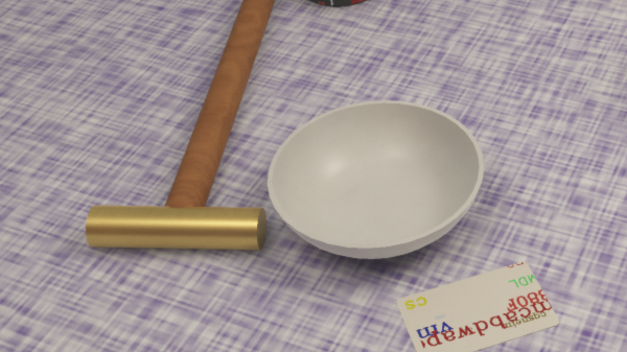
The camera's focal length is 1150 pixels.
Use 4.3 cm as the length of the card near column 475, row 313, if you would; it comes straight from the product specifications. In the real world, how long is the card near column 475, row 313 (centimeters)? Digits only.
4.3
